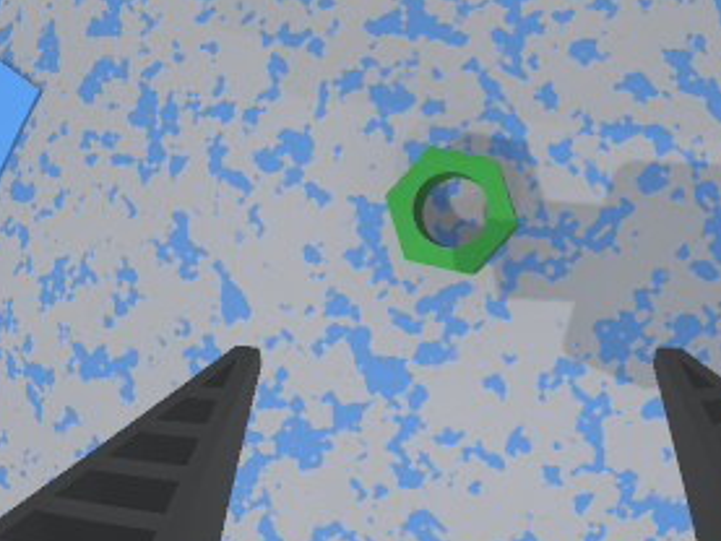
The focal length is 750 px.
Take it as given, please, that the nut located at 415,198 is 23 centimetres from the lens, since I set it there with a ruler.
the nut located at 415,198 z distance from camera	23 centimetres.
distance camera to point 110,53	28 centimetres.
